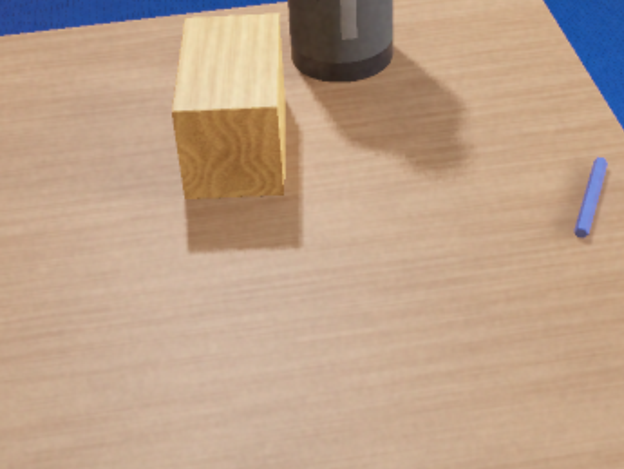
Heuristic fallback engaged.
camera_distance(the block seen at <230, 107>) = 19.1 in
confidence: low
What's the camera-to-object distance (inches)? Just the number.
23.6

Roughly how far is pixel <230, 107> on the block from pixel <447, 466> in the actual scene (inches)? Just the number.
8.7

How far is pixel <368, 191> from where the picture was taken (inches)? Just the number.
25.1

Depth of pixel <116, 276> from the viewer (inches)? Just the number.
23.4

